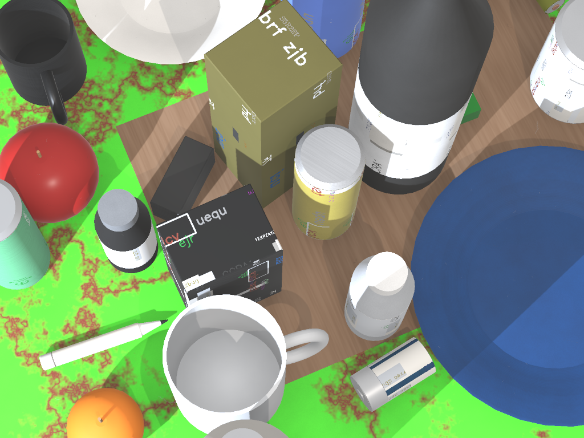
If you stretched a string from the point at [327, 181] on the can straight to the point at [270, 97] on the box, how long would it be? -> ~3.3 in
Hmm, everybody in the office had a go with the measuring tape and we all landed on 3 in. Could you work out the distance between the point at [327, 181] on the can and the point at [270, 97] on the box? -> 3 in
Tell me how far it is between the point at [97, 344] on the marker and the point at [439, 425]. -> ~10.2 in
